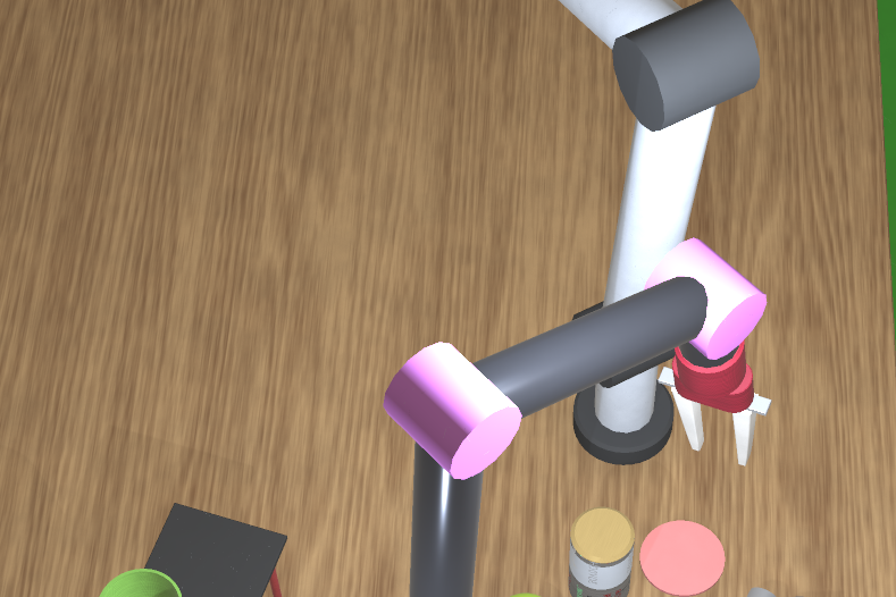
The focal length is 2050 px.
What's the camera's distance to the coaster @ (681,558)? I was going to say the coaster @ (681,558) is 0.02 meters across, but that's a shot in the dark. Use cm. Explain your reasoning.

Physical size ≈ 9.1 cm
Opposite edges: (639, 558), (723, 558)
Size in the image = 723 − 639 = 84 px
Depth = focal length × physical size ÷ size in the image = 2050 × 9.1 ÷ 84 = 222.1 cm
